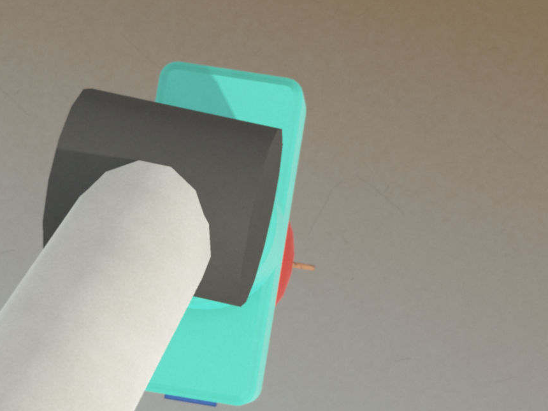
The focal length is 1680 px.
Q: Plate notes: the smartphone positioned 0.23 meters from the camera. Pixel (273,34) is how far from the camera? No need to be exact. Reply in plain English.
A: The depth is 1.26 meters.
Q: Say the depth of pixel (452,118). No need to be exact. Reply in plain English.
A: About 1.22 meters from the camera.
